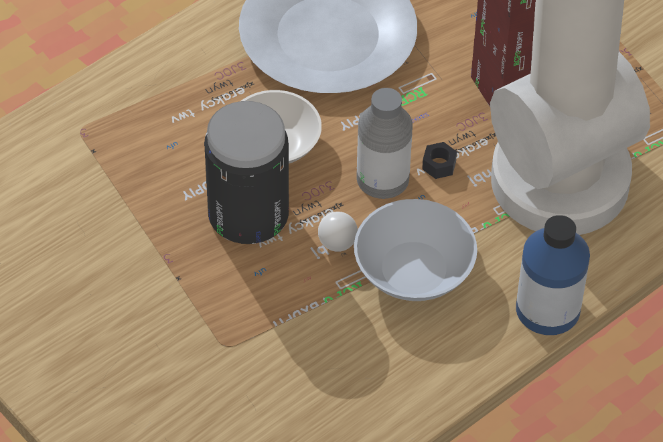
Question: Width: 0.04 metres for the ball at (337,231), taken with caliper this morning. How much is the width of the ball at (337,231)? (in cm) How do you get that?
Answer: Real span ≈ 4.0 cm (given)
No estimate is needed, so the answer is 4.0 cm.
